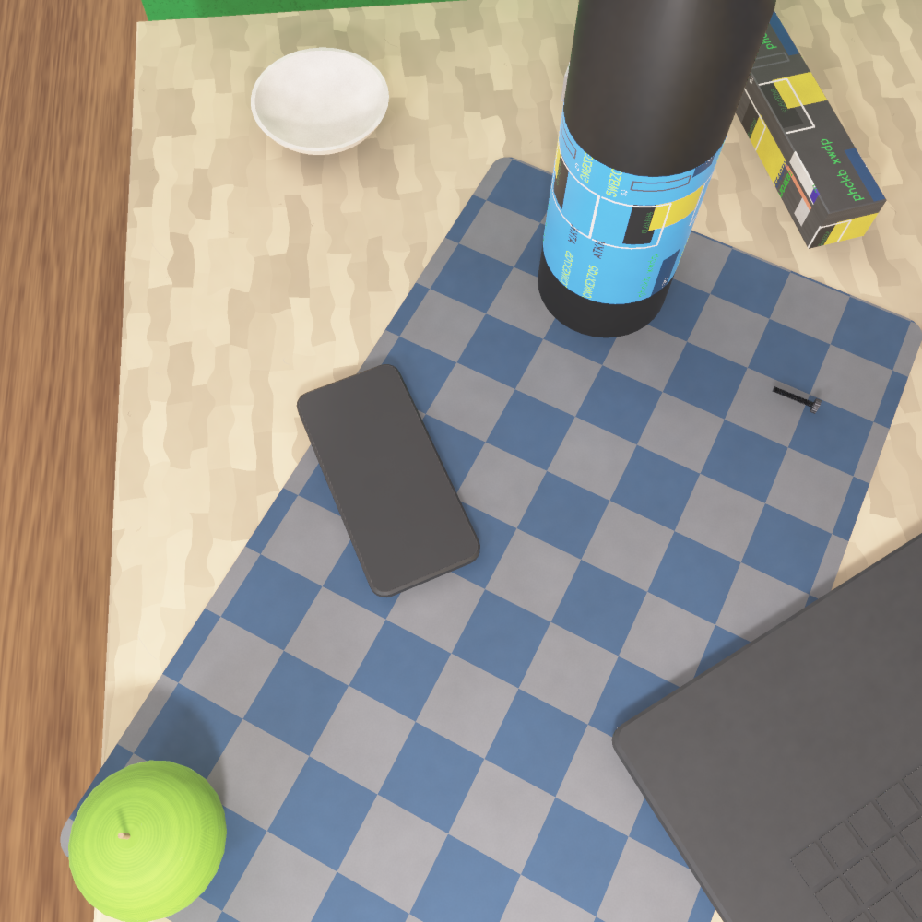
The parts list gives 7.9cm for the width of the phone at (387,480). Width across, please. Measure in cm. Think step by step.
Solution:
True size = 7.9 cm (as stated)
There's nothing to calculate: the width is 7.9 cm.
